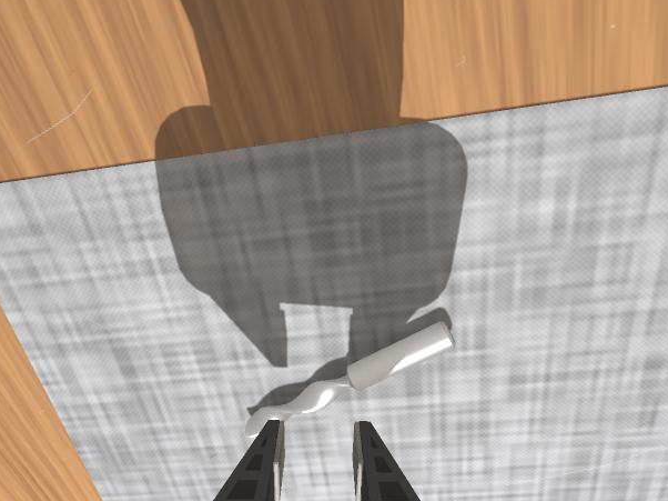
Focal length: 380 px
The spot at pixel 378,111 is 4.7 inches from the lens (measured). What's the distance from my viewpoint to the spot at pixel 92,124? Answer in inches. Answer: ~4.8 inches
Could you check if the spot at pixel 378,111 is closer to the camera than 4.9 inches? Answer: Yes
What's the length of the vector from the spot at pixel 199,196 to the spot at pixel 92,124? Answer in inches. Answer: ~1.5 inches
